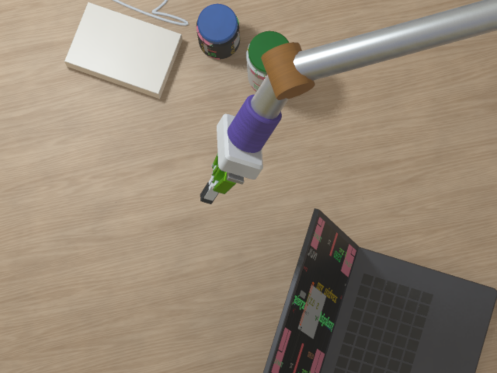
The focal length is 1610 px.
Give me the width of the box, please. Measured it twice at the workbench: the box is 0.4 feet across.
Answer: 0.4 feet
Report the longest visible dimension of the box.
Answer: Approx. 0.6 feet
